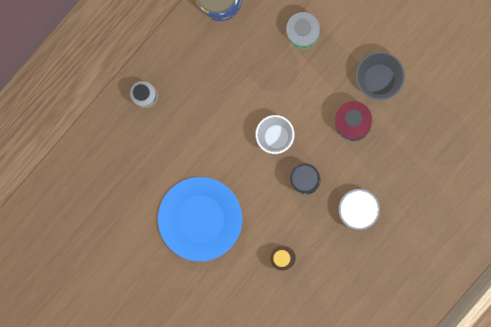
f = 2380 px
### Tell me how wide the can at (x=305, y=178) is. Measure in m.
About 0.05 meters

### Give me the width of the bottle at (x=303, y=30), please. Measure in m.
About 0.06 meters

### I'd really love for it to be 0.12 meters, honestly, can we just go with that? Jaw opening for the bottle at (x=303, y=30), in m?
About 0.06 meters

